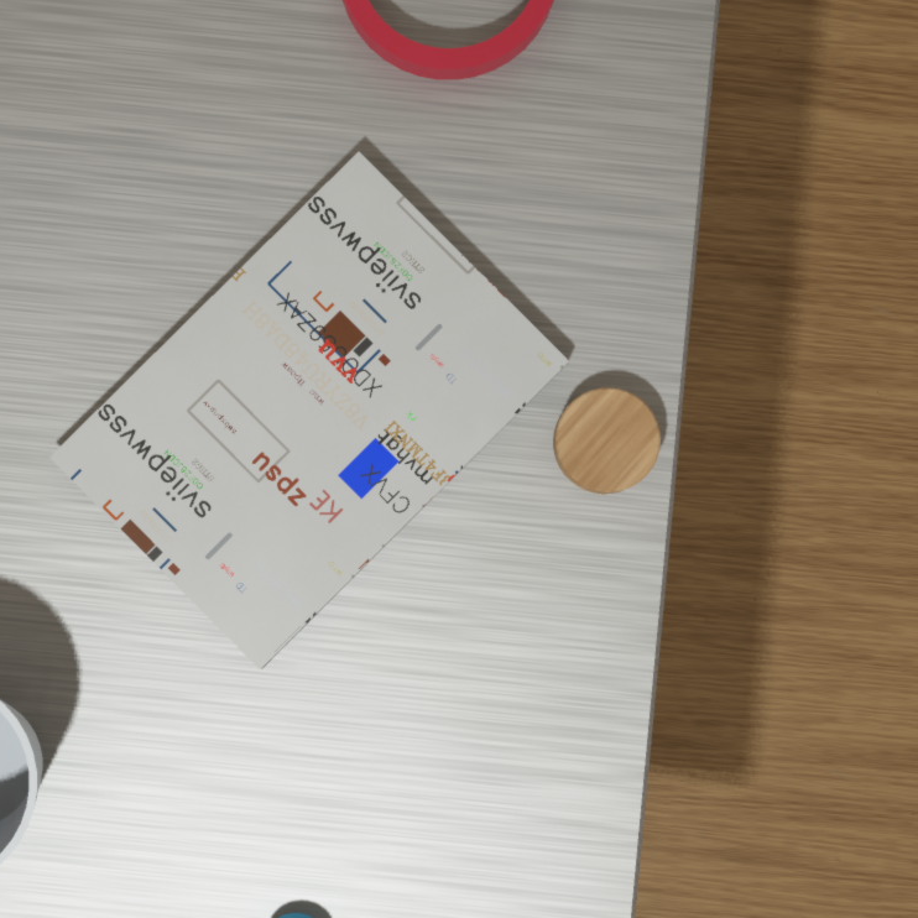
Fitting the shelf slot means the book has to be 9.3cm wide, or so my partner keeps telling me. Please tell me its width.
~12.4cm.
